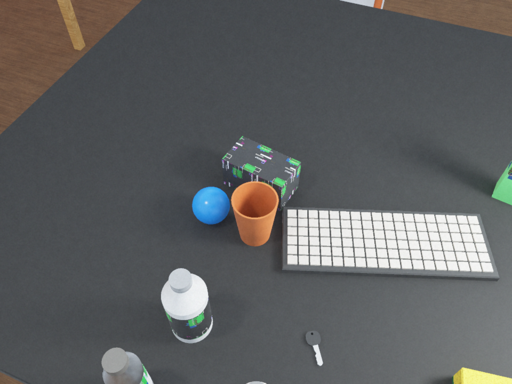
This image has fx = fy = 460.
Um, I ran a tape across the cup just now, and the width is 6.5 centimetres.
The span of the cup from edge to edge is 6.5 centimetres.
